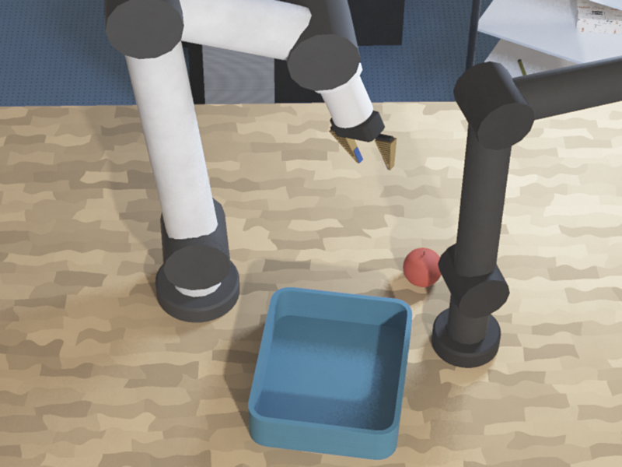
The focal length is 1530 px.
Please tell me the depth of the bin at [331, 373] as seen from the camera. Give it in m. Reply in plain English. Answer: The z-distance from the camera to the bin at [331, 373] is 2.4 metres.
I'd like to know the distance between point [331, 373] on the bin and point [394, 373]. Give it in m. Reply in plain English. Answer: The straight-line distance between point [331, 373] on the bin and point [394, 373] is 0.1 metres.
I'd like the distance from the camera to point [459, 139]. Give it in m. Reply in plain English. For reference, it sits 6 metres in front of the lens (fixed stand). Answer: The camera is separated from point [459, 139] by 6 metres.
